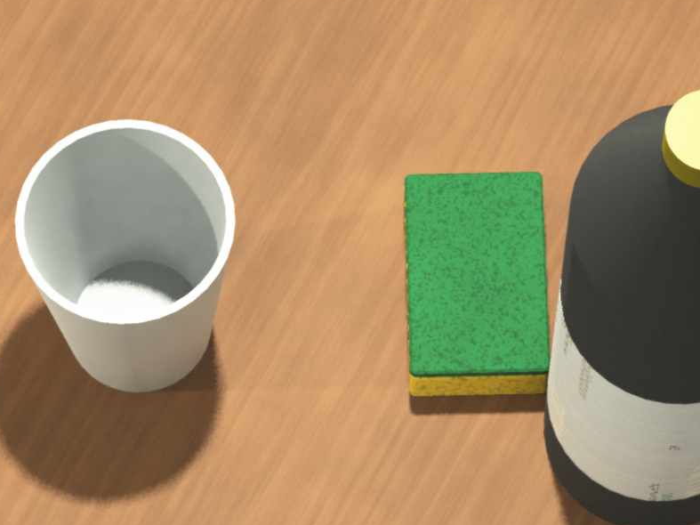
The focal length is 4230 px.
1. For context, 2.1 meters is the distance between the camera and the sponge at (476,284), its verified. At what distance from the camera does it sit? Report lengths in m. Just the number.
2.1
